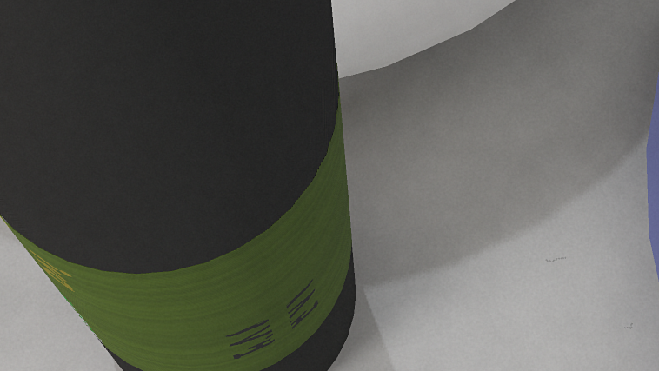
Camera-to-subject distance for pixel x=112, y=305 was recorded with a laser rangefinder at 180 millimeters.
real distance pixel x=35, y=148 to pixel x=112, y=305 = 45 millimeters
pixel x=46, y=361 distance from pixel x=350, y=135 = 70 millimeters
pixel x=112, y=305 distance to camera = 180 millimeters
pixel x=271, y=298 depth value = 189 millimeters
